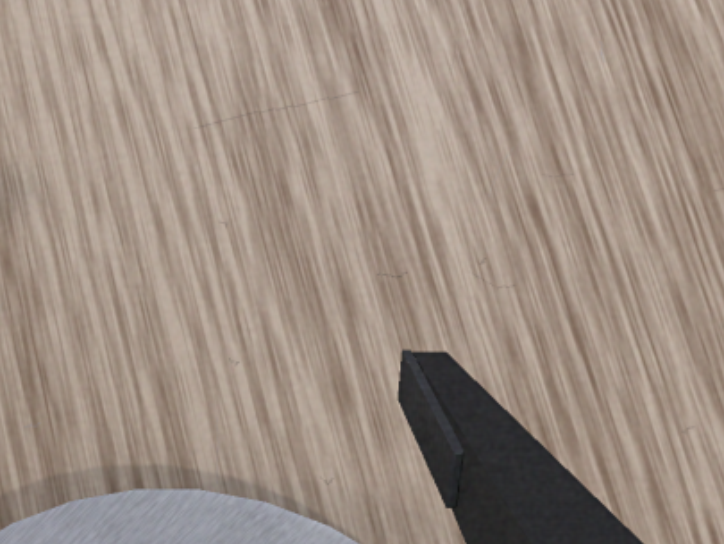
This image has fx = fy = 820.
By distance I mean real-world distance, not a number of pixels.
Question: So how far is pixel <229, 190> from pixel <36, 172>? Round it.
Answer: 7 cm.

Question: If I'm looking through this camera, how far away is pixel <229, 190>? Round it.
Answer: 30 cm.

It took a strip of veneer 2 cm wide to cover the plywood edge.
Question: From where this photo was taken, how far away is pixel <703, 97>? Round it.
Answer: 32 cm.

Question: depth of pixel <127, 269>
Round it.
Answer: 29 cm.

